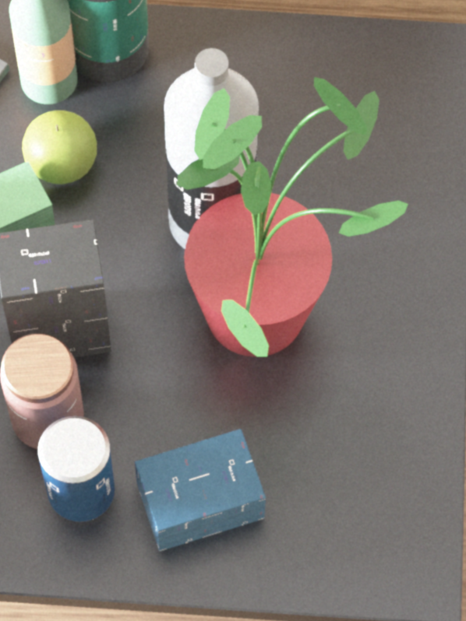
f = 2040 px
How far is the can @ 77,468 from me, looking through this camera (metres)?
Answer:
1.87 metres
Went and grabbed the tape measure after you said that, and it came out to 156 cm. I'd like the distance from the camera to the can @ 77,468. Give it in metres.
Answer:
1.56 metres
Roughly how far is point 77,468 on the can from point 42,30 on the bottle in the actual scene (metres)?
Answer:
0.38 metres
